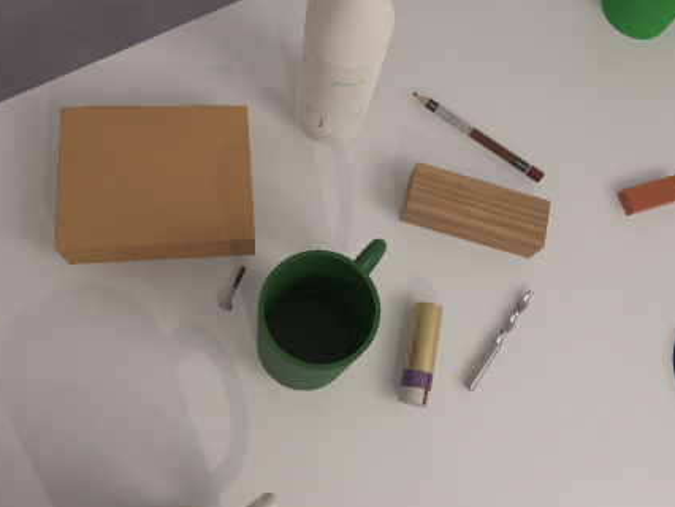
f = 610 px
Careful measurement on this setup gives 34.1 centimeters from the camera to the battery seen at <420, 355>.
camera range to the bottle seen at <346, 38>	29.7 centimeters
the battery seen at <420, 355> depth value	34.1 centimeters
